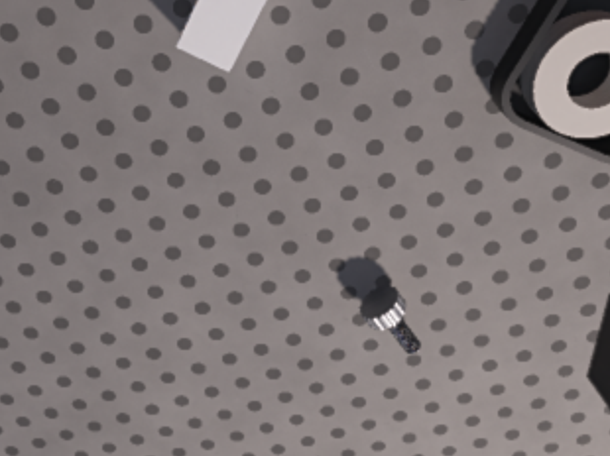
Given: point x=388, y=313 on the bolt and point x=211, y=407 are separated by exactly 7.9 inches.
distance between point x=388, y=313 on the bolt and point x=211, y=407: 7.9 inches
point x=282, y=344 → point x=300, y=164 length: 6.9 inches
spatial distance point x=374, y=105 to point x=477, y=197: 4.5 inches
